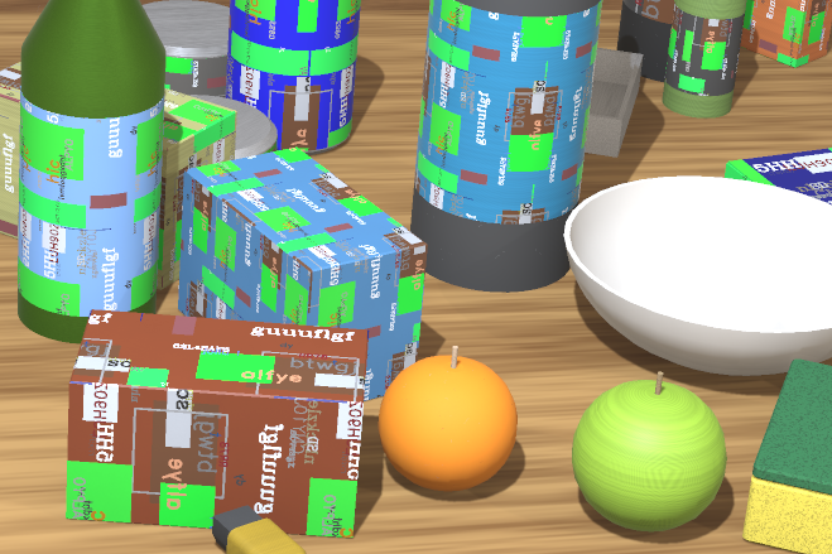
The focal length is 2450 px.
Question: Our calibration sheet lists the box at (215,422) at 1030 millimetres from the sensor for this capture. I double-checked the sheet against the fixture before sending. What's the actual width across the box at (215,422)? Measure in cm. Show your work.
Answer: Distance from the camera = 103.0 cm (your figure)
Edges: (68, 413), (360, 434)
Size in pixels = √((360 - 68)² + (434 - 413)²) = 293 px
Real size = distance from the camera × size in pixels / focal length = 103.0 × 293 / 2450 = 12.3 cm
